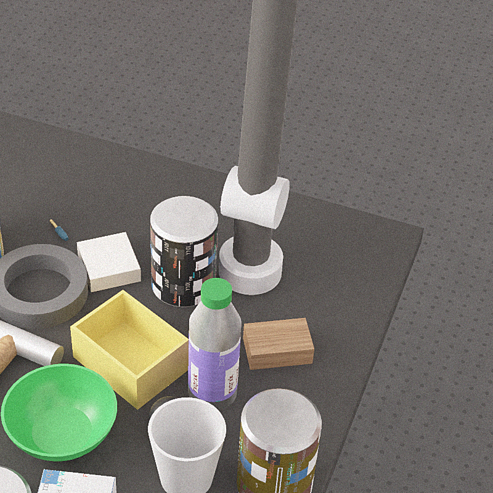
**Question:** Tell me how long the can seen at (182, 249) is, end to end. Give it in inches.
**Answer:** 4.9 inches.

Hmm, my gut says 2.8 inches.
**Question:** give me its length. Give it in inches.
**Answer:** 4.9 inches.

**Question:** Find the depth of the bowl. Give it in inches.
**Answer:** 45.3 inches.

